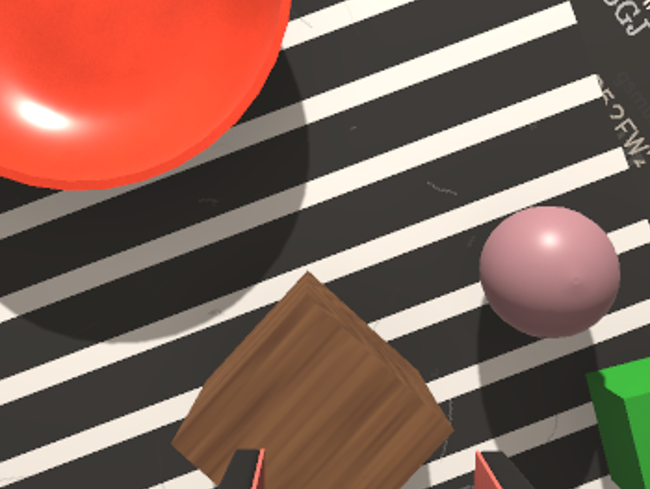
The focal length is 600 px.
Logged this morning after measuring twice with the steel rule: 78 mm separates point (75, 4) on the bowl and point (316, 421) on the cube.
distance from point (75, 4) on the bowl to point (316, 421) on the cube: 78 mm
